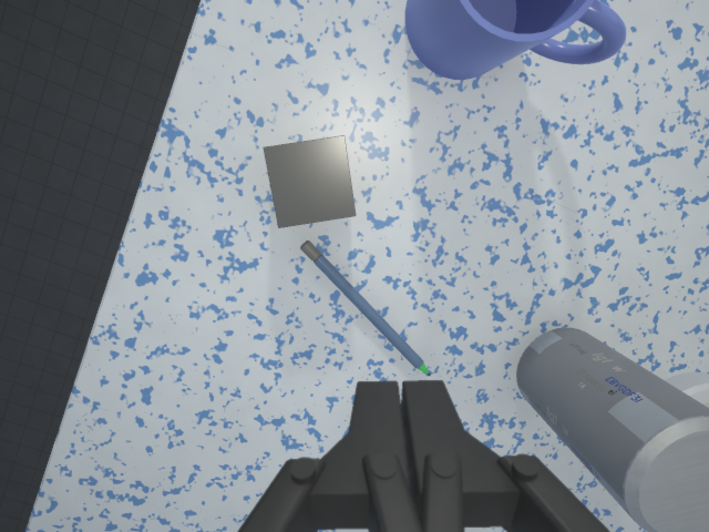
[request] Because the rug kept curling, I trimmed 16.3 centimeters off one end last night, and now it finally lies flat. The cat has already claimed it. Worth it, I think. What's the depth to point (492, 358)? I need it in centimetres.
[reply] 31.6 centimeters
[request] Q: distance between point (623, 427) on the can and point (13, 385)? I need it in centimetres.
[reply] 144.2 centimeters
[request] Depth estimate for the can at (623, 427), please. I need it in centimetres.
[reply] 21.5 centimeters
